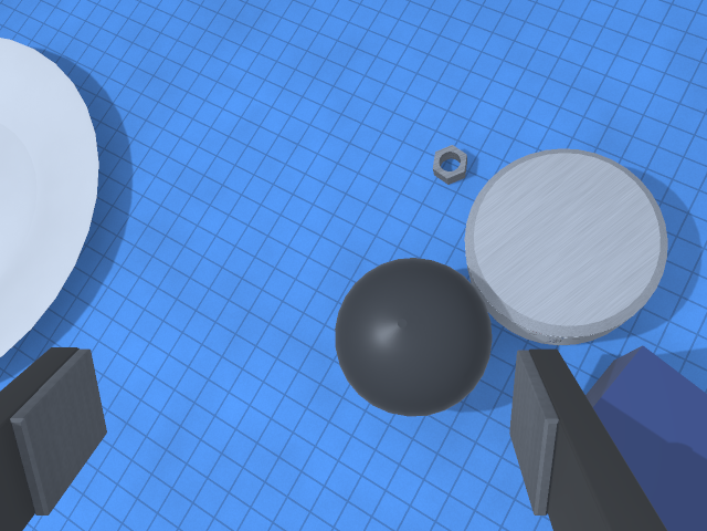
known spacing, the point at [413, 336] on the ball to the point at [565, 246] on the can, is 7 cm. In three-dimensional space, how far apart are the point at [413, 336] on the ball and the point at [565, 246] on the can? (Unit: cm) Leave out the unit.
7

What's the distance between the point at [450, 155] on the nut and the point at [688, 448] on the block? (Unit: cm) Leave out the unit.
14.9

